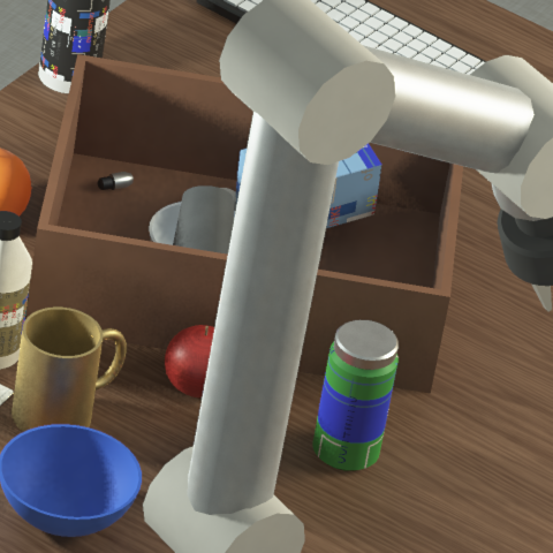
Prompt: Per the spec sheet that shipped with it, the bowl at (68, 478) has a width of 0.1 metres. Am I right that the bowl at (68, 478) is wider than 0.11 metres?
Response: No

